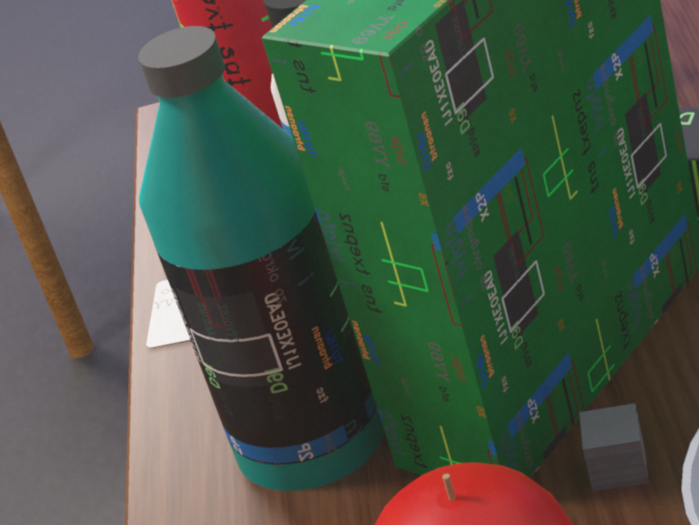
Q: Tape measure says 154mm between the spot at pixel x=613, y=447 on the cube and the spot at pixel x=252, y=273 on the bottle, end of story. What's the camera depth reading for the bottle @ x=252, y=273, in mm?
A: 681mm
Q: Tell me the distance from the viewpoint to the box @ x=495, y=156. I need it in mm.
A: 651mm
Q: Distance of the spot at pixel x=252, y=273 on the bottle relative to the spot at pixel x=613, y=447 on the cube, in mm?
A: 154mm
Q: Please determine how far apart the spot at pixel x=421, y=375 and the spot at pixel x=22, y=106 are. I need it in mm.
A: 1851mm
